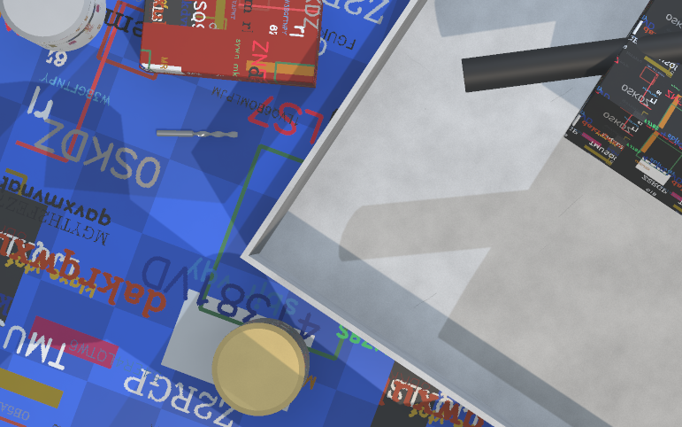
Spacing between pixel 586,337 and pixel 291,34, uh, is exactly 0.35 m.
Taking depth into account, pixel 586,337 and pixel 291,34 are 0.35 m apart.
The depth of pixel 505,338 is 2.54 m.
